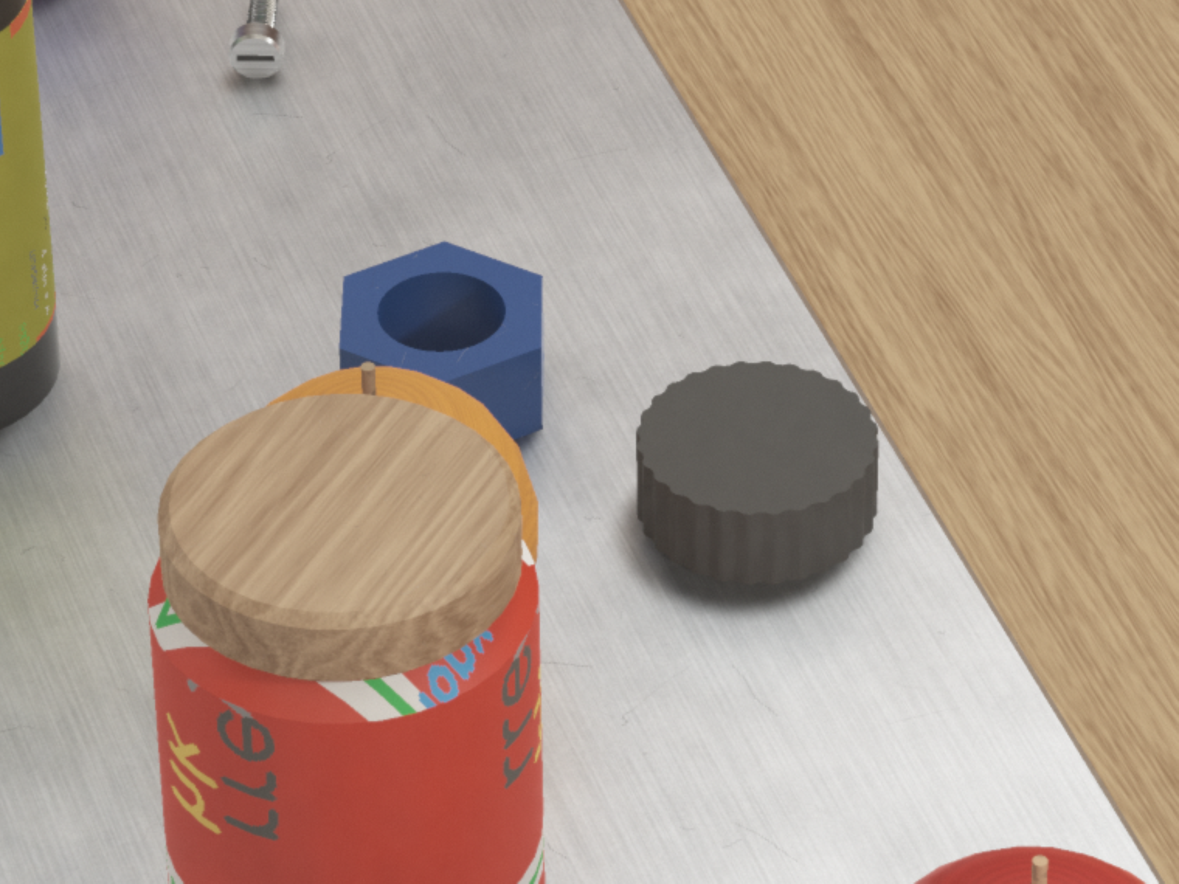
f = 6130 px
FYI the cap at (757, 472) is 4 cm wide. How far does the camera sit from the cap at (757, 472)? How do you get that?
Physical span ≈ 4.0 cm (your figure)
Opposite edges: (636, 473), (877, 473)
Span in the image = 877 - 636 = 241 px
Depth = focal length × physical span / span in the image = 6130 × 4.0 / 241 = 101.7 cm
